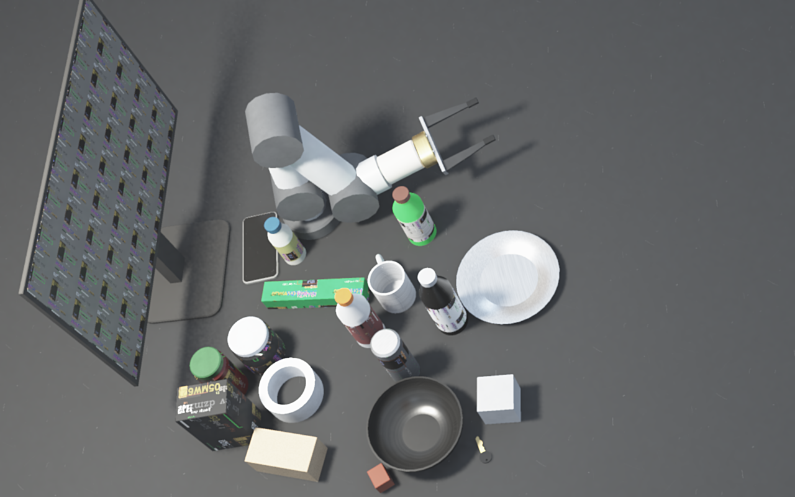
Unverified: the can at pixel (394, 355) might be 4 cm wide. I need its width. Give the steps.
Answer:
Distance from the camera ≈ 200.0 cm
Edge pixels: (382, 365), (407, 347)
Span in the image = √((407 - 382)² + (365 - 347)²) = 31 px
Focal length ≈ 1170 px
Real span = distance from the camera · span in the image / focal length = 200.0 · 31 / 1170 = 5.3 cm
